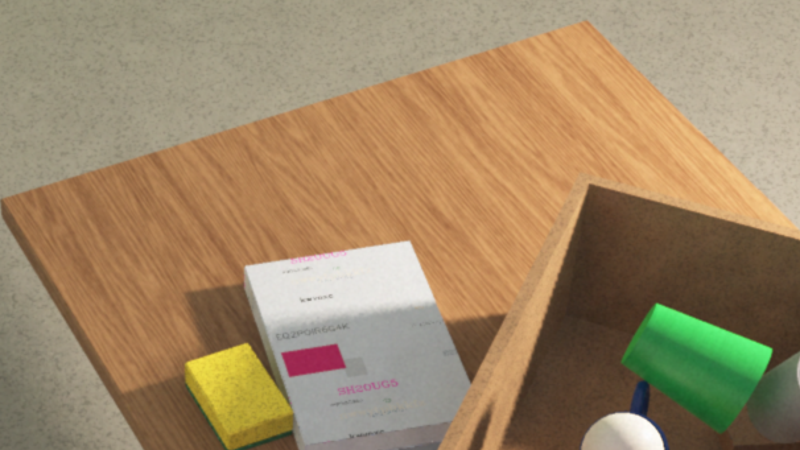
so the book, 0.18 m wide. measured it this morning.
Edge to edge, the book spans 0.18 m.
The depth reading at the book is 1.93 m.
